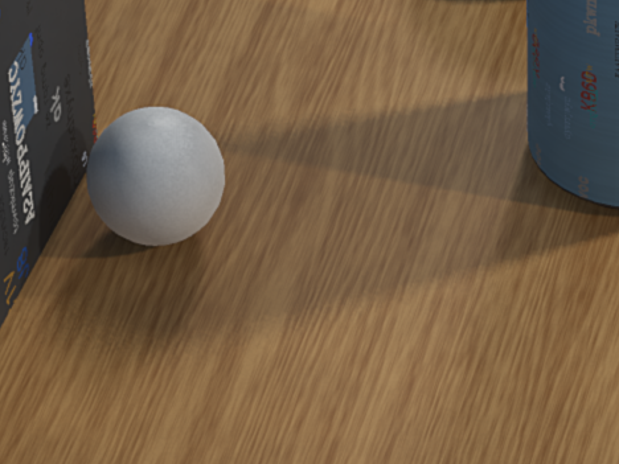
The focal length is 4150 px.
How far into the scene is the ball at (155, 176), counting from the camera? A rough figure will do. 117 centimetres
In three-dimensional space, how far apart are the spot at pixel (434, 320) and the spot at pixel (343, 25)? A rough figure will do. 14 centimetres
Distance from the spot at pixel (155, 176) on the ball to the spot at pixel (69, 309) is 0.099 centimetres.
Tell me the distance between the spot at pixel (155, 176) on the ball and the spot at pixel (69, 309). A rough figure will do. It looks closer to 5 centimetres, so I'd double-check that 0.099 centimetres.
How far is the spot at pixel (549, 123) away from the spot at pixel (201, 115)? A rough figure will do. 11 centimetres
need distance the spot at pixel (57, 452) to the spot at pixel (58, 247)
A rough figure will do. 8 centimetres
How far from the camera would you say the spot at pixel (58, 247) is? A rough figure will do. 120 centimetres
